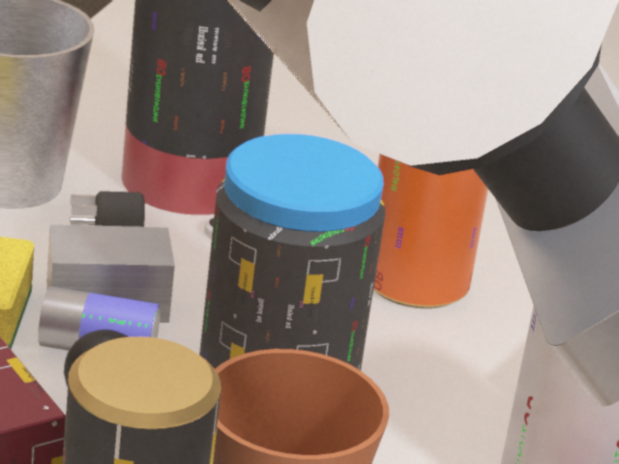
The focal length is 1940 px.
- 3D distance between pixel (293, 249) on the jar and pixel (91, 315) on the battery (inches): 5.3
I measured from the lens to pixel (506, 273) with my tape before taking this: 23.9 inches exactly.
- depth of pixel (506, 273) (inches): 23.9
